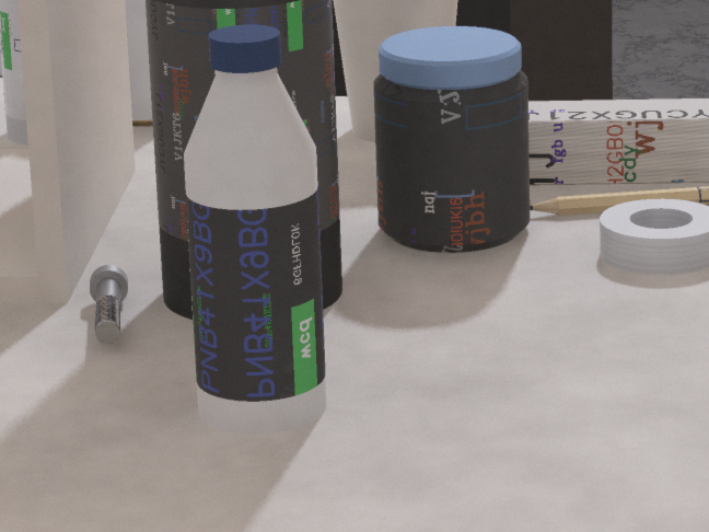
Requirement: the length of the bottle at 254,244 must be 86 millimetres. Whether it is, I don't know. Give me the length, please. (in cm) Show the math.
Depth ~ 108.4 cm
Endpoints: (243, 25), (264, 433)
Apparent size = sqrt((264 - 243)**2 + (433 - 25)**2) = 409 px
Focal length ~ 2560 px
Physical size = depth * apparent size / focal length = 108.4 * 409 / 2560 = 17.3 cm
